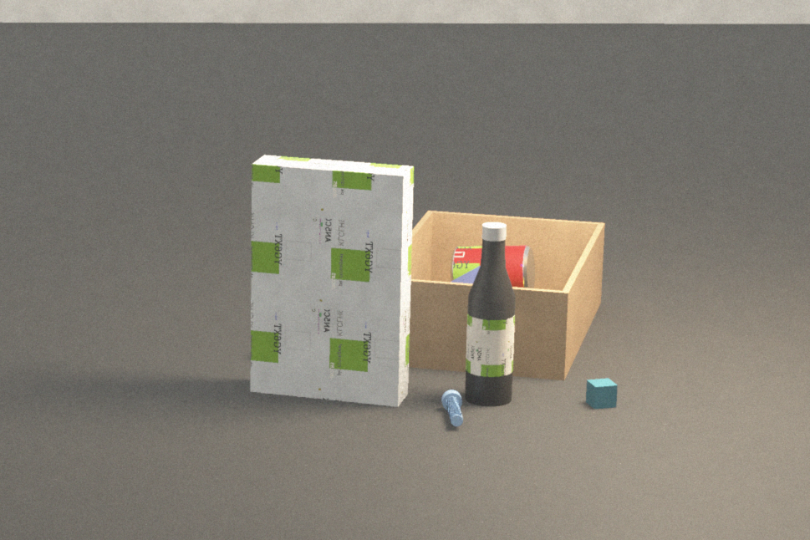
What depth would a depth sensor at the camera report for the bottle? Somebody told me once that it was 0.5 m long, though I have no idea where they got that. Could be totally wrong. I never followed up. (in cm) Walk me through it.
Physical span ≈ 23.6 cm
Edge pixels: (487, 406), (494, 223)
Span in the image = √((494 − 487)² + (406 − 223)²) = 183 px
Focal length ≈ 2460 px
Distance from the camera = focal length × physical span ÷ span in the image = 2460 × 23.6 ÷ 183 = 317.2 cm
